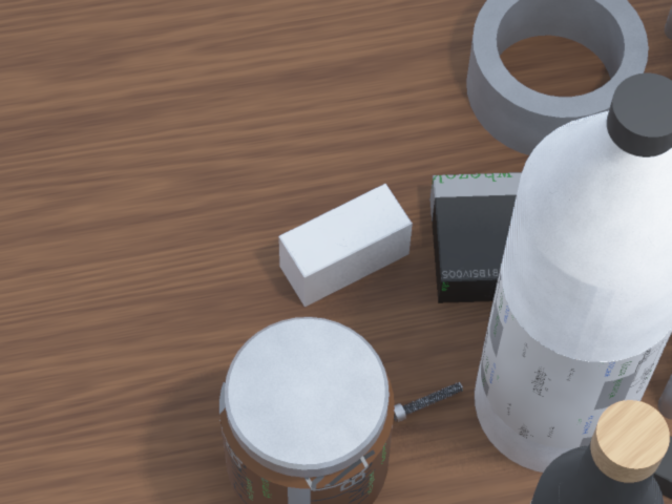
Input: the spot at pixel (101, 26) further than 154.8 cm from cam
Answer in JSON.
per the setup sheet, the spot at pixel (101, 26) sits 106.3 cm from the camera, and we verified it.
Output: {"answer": false}
